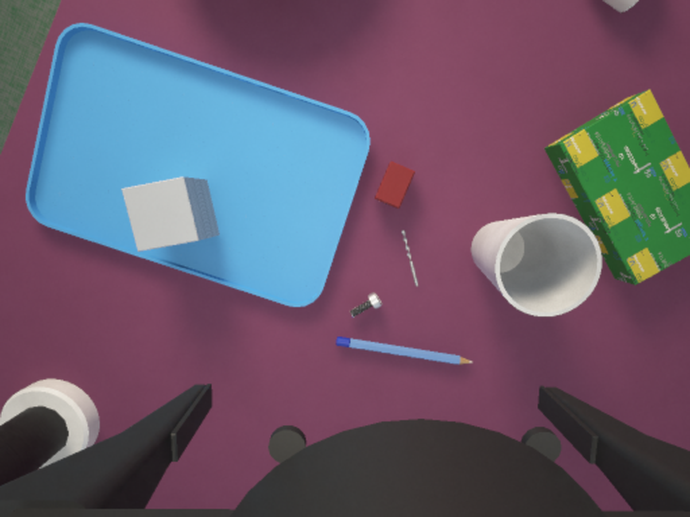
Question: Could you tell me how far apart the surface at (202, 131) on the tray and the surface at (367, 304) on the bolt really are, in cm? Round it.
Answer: 22

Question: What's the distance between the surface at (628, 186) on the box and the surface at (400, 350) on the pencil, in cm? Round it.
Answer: 24

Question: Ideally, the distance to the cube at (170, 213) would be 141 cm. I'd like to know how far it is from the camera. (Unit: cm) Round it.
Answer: 32

